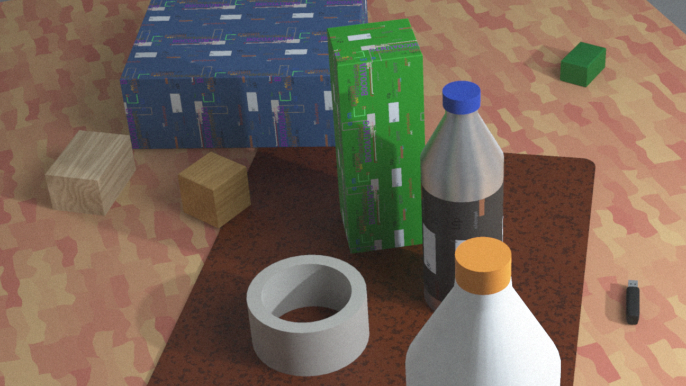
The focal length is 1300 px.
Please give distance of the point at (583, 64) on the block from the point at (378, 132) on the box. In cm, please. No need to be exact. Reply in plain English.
Somewhere around 37 cm.

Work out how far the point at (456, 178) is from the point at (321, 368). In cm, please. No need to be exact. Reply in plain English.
19 cm or so.

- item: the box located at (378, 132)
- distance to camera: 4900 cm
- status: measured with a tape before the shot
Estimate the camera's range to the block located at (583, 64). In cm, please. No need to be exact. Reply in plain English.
Around 140 cm.

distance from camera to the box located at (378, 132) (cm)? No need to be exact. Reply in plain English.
4900 cm can't be right. It looks like about 113 cm.

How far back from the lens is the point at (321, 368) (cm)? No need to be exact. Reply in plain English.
107 cm from the camera.

